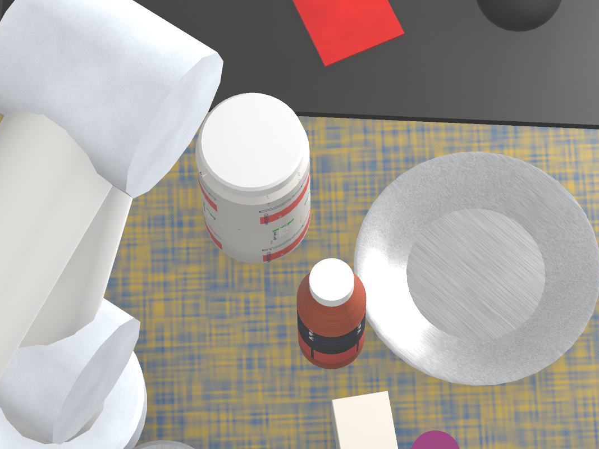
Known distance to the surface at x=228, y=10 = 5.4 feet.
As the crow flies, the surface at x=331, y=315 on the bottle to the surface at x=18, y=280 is 1 foot.
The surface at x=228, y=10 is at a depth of 5.4 feet.
